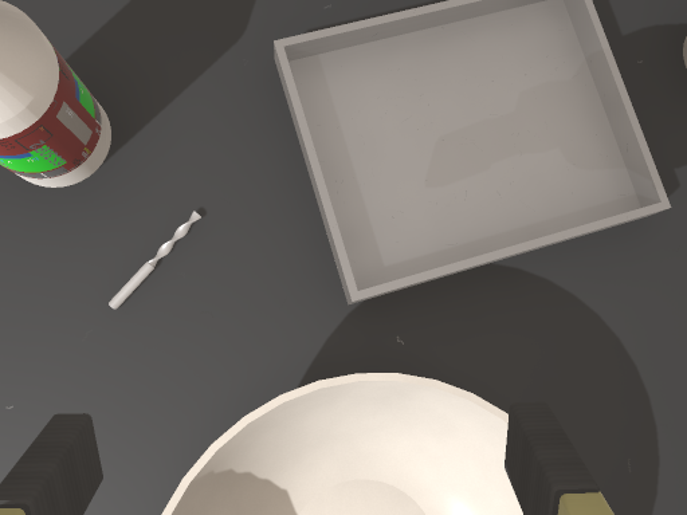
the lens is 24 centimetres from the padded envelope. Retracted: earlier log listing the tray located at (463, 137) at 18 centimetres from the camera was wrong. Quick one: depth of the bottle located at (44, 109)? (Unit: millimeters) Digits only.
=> 218
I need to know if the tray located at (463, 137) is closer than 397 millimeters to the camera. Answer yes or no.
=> Yes
